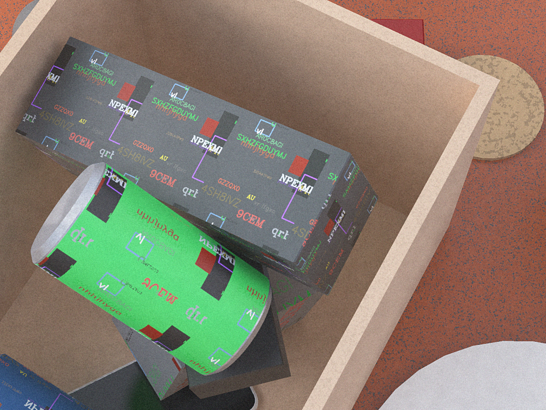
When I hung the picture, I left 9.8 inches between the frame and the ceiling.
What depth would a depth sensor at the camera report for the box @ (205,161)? 24.6 inches
